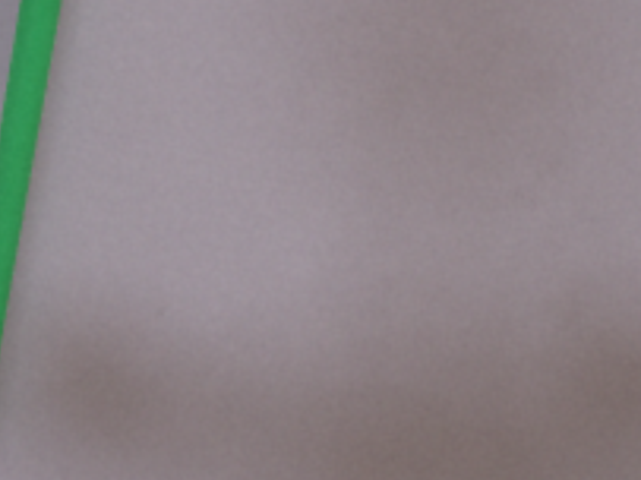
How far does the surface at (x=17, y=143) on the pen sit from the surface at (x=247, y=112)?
4.4 cm.

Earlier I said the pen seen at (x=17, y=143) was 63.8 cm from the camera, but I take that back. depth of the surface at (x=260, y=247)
20.8 cm.

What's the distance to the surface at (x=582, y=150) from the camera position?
20.8 cm.

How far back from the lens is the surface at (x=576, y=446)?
23.9 cm.

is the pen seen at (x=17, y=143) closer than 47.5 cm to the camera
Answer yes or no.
Yes.

